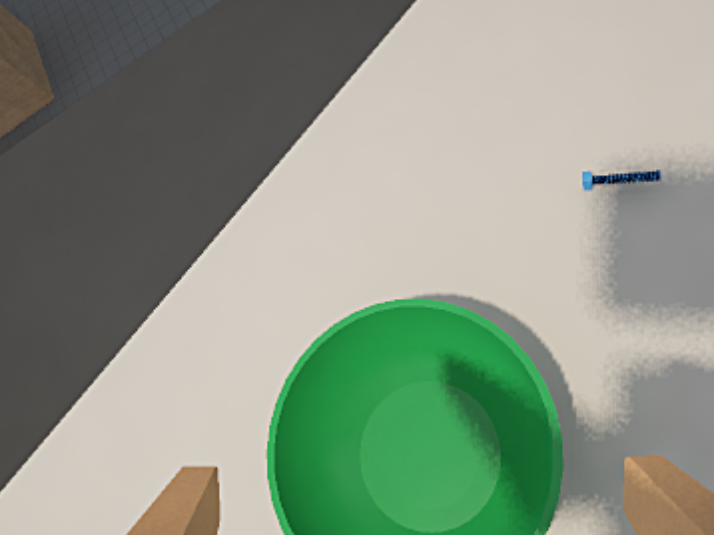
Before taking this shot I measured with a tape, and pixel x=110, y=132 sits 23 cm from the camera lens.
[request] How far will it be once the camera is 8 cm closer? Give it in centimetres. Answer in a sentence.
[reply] That would be 15 cm.
